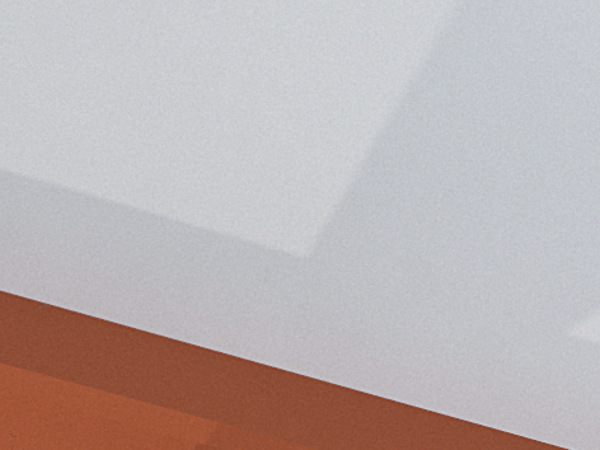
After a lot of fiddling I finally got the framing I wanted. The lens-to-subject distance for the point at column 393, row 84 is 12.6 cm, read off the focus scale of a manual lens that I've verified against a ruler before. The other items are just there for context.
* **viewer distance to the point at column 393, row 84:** 12.6 cm.
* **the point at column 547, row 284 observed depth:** 14.1 cm.
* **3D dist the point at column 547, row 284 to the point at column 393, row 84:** 4.1 cm.
